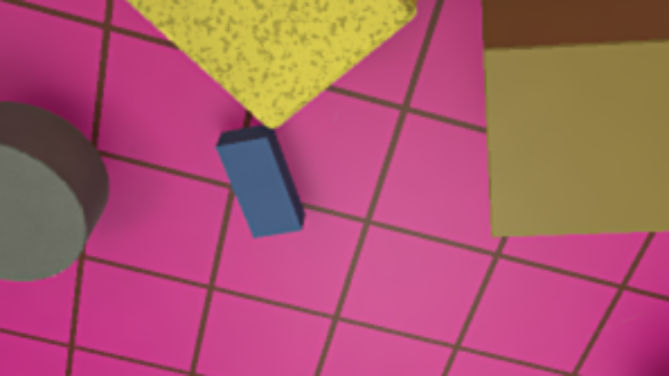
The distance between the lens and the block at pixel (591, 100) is 25 centimetres.
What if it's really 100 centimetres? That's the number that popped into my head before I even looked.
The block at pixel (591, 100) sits 25 centimetres from the camera.
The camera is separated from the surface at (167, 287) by 37 centimetres.
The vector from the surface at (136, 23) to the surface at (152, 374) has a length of 16 centimetres.
